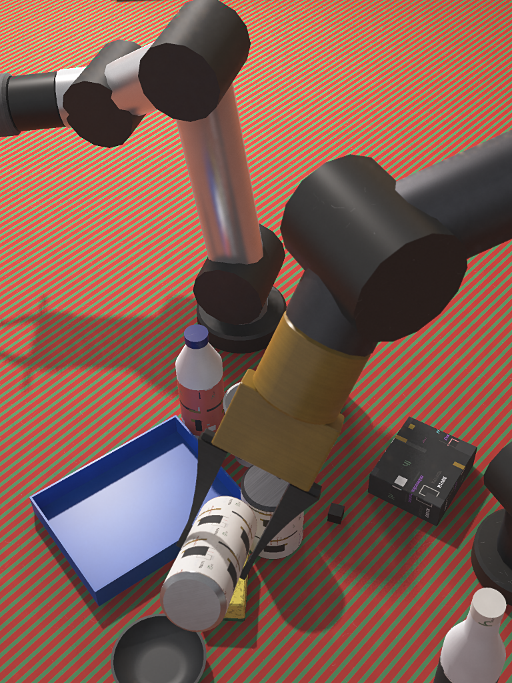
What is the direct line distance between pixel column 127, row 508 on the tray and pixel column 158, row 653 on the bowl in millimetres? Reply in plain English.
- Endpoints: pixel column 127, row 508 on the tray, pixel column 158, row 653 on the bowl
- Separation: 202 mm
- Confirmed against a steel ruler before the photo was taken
Using the given value, 202 mm.

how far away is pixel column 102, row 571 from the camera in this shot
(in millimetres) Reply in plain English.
The depth is 1167 mm.

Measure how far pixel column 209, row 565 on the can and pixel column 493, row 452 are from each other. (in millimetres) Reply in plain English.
Straight line: 639 mm.

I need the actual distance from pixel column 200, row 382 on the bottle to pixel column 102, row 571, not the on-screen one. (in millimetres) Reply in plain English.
I get 258 mm.

